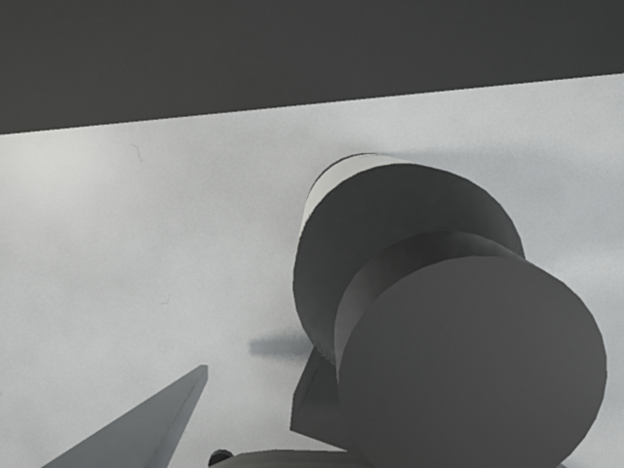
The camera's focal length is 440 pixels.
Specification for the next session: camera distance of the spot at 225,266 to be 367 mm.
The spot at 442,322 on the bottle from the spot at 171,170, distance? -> 134 mm
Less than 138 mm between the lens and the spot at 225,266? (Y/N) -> N
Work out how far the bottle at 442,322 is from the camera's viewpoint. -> 48 mm
